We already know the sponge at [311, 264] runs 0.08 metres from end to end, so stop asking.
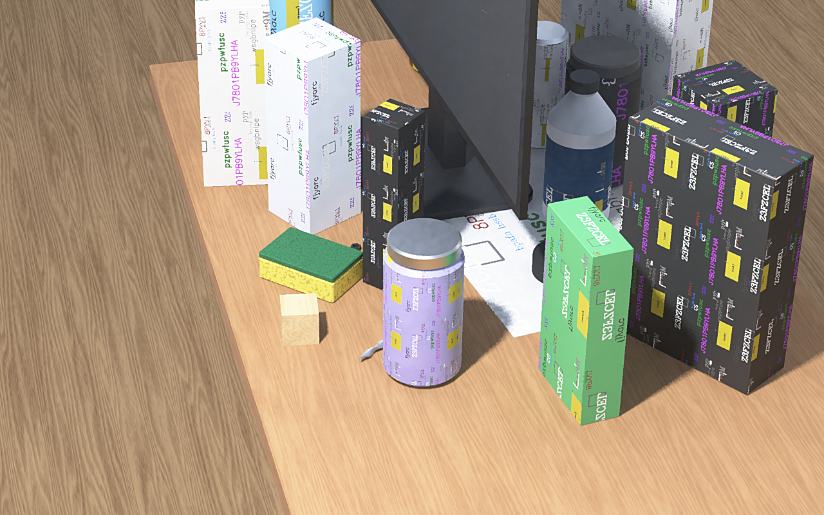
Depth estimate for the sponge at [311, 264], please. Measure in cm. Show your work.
Real size ≈ 8.0 cm (given)
Edge pixels: (263, 248), (357, 280)
Apparent size = √((357 − 263)² + (280 − 248)²) = 99 px
Focal length ≈ 2000 px
Depth = focal length × real size / apparent size = 2000 × 8.0 / 99 = 161.6 cm
